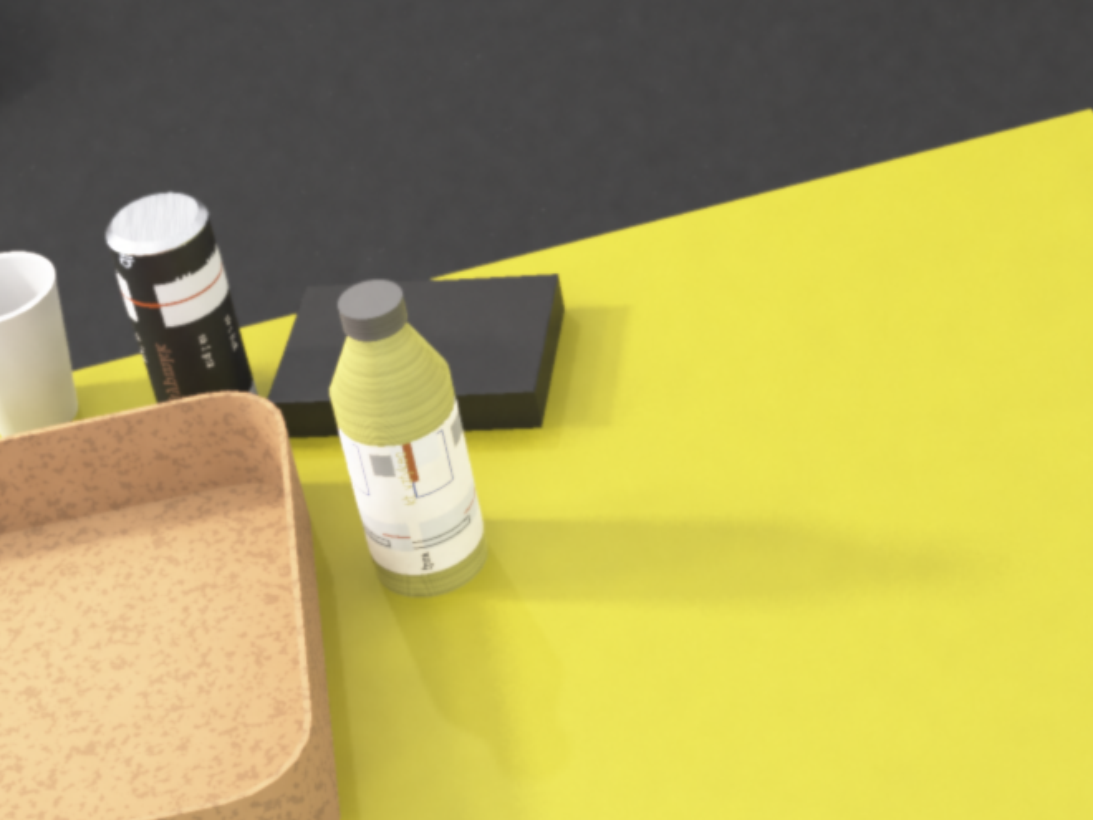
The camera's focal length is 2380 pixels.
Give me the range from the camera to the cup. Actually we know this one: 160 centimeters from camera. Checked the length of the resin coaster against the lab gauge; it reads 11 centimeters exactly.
160 centimeters
